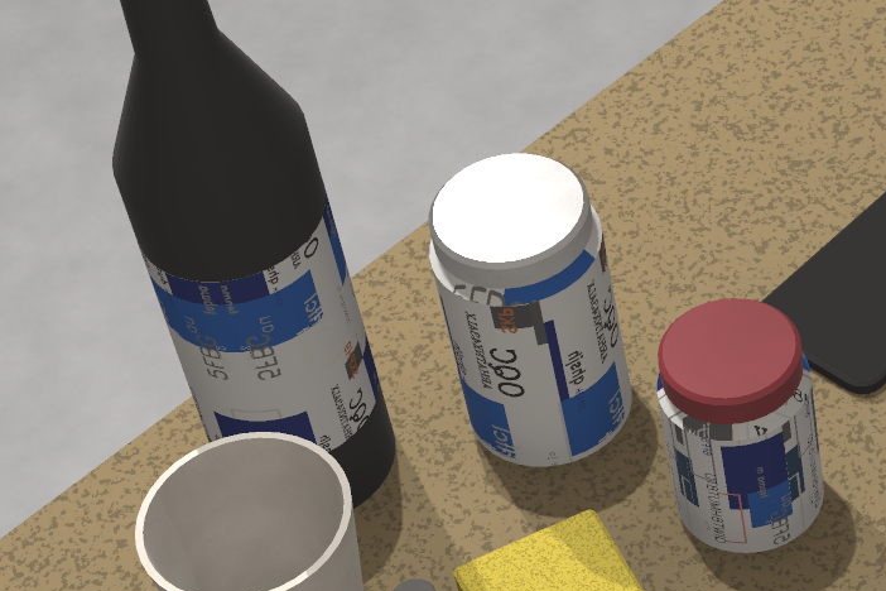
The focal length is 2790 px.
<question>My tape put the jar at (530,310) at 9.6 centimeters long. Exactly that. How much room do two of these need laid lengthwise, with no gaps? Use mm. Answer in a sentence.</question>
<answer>That comes to 192 mm.</answer>
